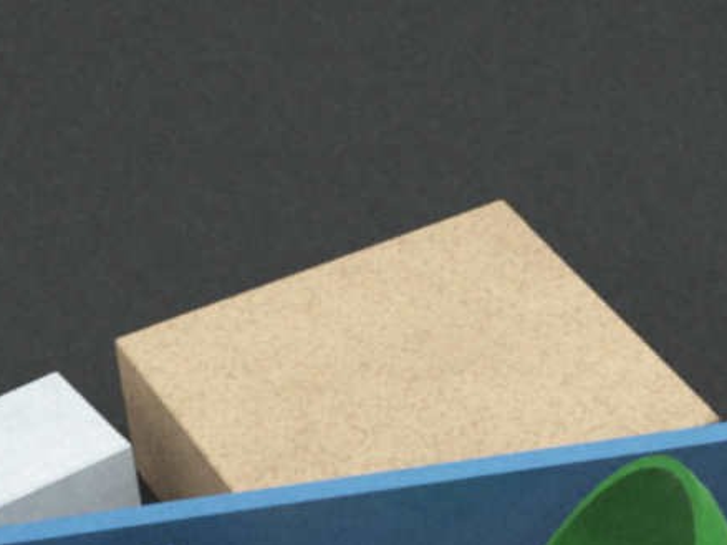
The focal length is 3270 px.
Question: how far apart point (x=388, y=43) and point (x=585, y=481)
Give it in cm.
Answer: 50 centimetres

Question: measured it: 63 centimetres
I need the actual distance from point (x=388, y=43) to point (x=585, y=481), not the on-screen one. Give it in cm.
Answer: 63 centimetres

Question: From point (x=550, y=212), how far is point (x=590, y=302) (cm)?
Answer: 18 centimetres

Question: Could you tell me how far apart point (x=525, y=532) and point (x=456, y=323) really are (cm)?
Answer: 30 centimetres

